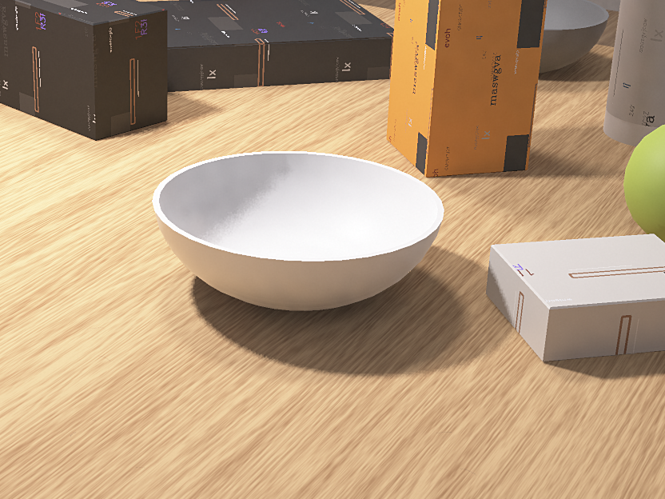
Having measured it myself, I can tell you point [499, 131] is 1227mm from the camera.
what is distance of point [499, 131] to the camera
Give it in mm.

1227mm

